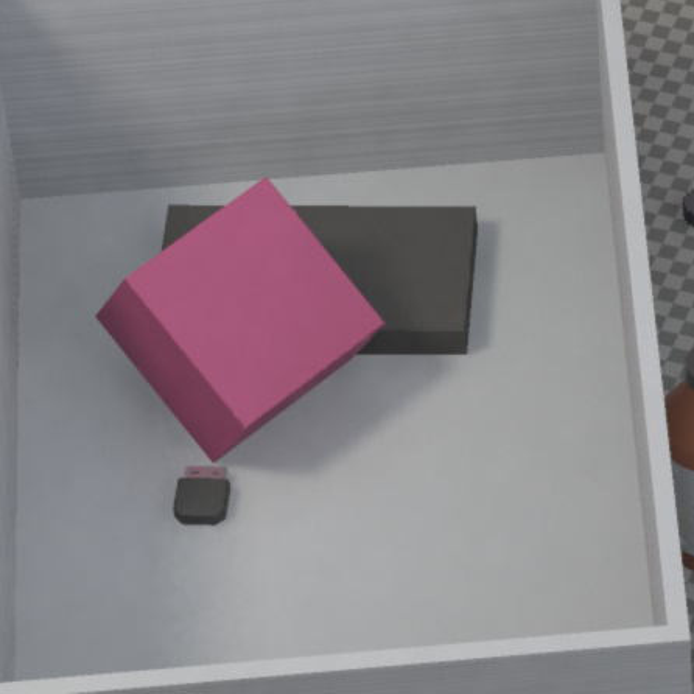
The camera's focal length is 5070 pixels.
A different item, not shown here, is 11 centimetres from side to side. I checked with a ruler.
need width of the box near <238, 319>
Roughly 13 centimetres

